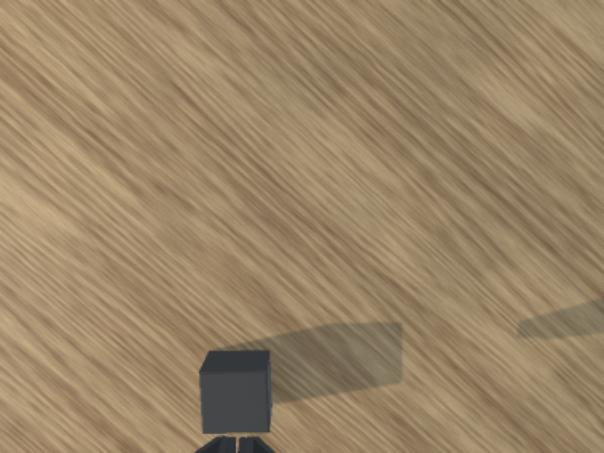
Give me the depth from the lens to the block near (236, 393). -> 17.3cm
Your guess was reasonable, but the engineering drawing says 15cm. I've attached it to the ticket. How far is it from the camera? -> 15cm
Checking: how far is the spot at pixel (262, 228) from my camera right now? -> 16.4cm
